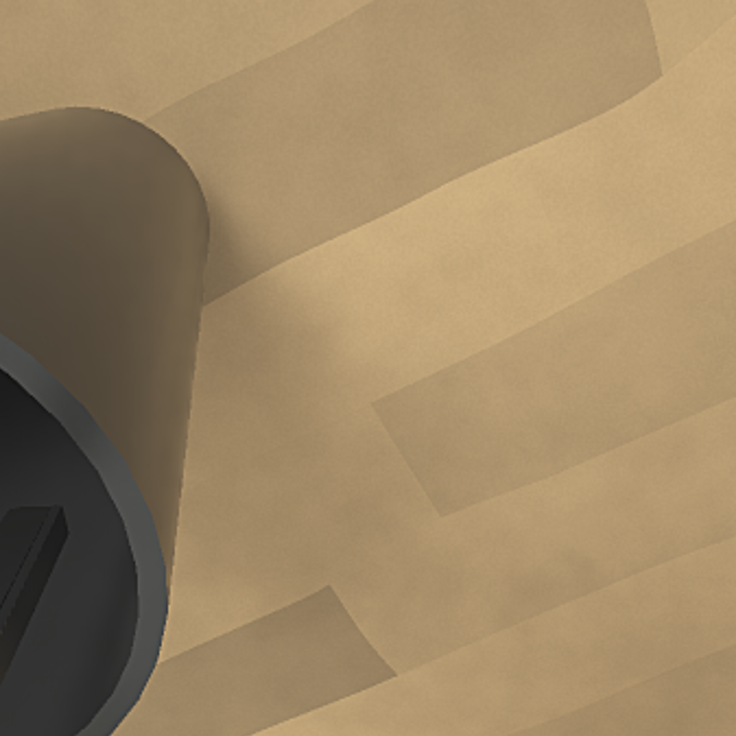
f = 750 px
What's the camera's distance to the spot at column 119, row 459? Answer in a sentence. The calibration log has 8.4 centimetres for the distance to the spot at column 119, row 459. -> In camera coordinates, the spot at column 119, row 459 has a depth of 8.4 centimetres.
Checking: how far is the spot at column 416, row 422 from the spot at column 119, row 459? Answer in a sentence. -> A straight line from the spot at column 416, row 422 to the spot at column 119, row 459 would be 16.2 centimetres long.
